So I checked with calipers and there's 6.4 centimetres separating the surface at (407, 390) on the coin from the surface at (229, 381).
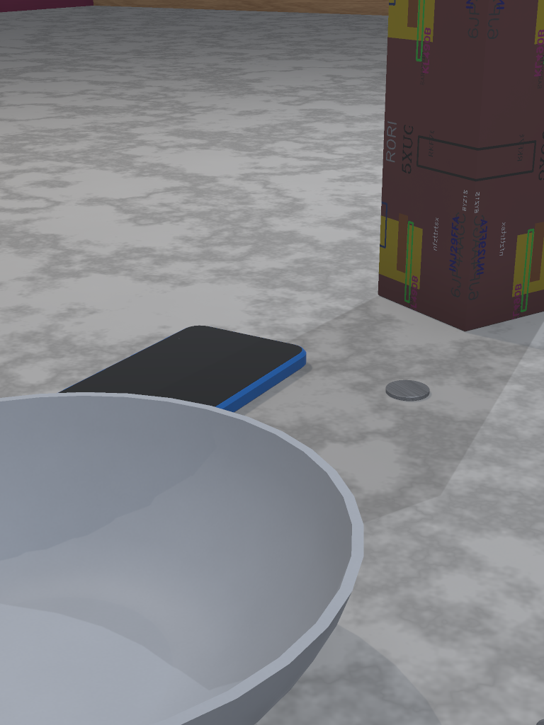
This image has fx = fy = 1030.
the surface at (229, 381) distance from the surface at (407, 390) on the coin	6.4 centimetres
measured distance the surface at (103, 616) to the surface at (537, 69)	28 centimetres
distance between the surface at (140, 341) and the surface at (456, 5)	18.1 centimetres
